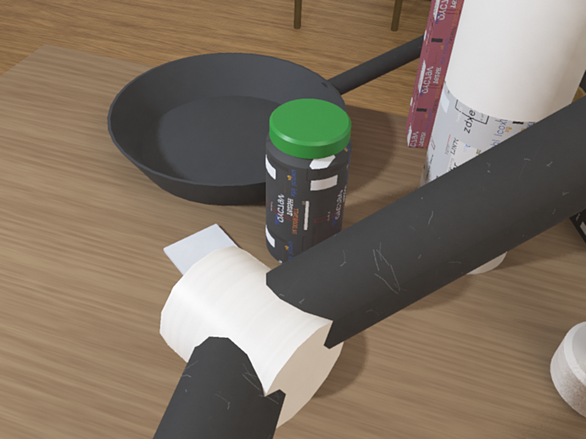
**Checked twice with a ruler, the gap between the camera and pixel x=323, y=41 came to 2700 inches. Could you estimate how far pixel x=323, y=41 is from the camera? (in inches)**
That 2700 inches doesn't fit this picture. I'd estimate 84.1 inches.

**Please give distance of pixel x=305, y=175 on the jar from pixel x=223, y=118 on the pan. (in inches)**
It's about 10.2 inches.

